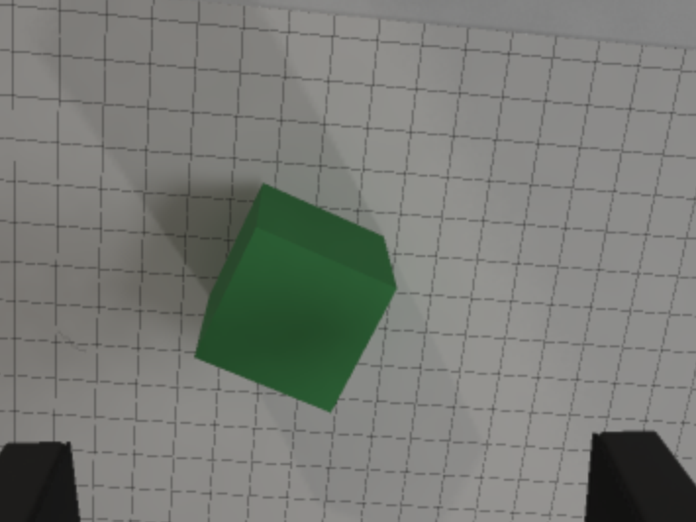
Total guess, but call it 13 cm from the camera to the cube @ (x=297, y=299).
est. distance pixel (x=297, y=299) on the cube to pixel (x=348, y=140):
4.1 cm
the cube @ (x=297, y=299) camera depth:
17.9 cm
